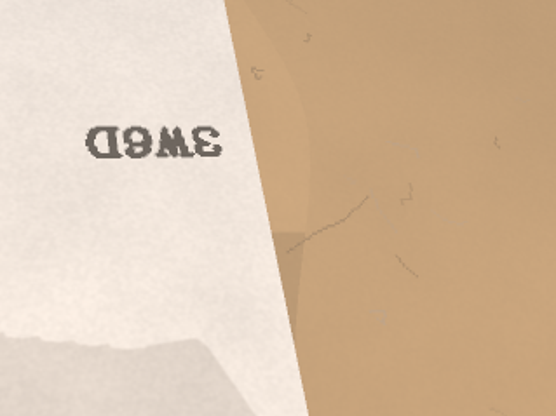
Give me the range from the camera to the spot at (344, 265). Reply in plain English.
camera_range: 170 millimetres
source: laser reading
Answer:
170 millimetres, going by the figure you gave.
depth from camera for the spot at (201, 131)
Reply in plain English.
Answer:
Depth: 178 millimetres.
